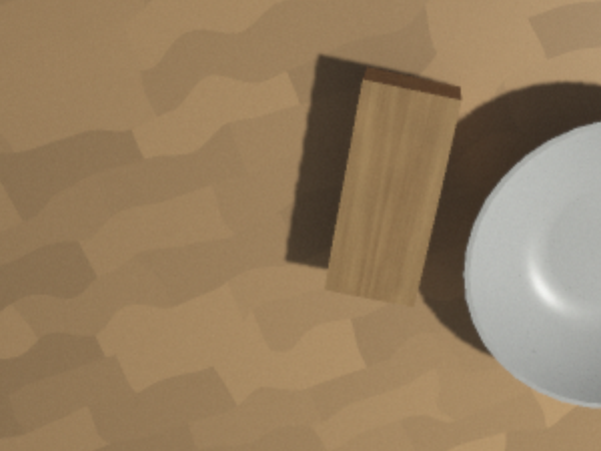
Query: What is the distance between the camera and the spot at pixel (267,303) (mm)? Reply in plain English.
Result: About 542 mm.
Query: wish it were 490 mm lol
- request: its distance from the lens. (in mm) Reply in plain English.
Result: Maybe 542 mm.
